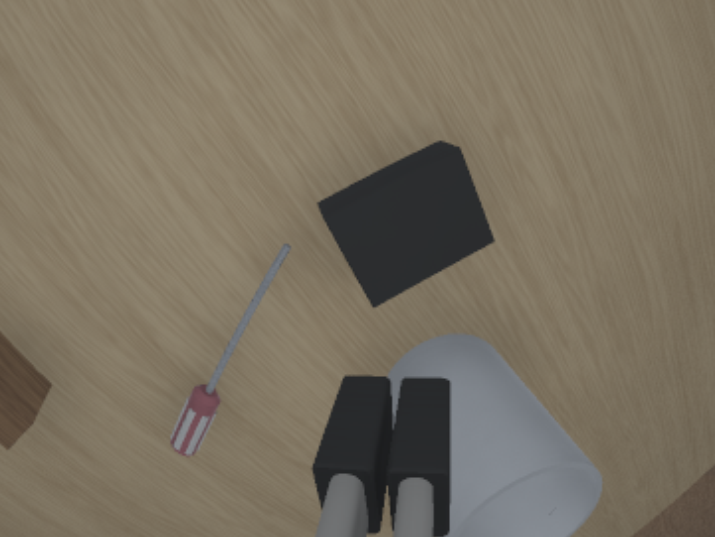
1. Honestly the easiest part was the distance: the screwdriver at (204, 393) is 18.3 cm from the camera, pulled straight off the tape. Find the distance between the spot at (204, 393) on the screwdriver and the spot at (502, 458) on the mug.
Roughly 12.1 cm
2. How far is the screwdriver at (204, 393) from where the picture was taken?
18.3 cm
